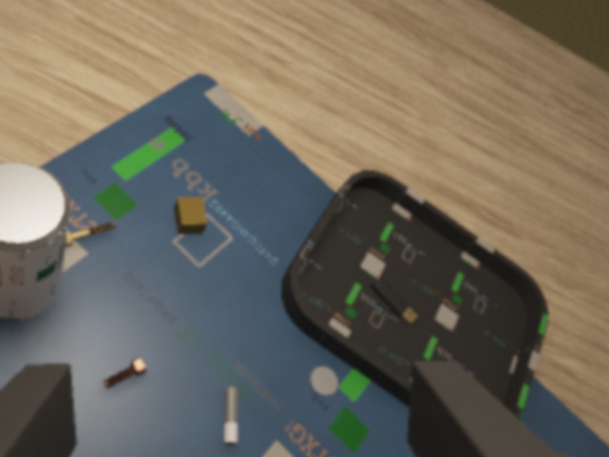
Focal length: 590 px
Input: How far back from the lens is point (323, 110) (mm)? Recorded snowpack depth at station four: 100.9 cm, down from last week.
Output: roughly 694 millimeters
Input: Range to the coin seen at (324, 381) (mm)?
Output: roughly 516 millimeters
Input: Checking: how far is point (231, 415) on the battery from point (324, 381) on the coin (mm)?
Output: roughly 97 millimeters
